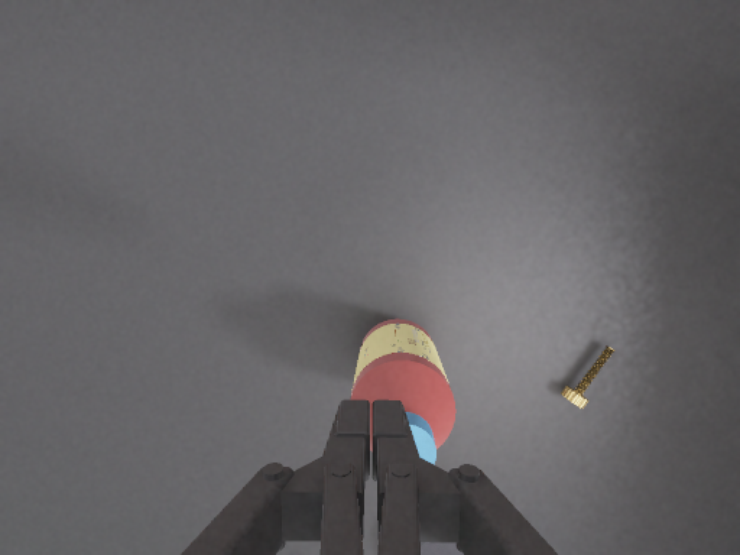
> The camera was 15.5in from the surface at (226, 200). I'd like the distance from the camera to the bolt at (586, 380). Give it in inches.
approximately 15.4in
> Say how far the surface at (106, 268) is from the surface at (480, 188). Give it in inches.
approximately 14.5in
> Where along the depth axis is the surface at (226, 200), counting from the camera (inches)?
15.5in
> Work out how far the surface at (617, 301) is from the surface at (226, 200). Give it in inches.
approximately 15in
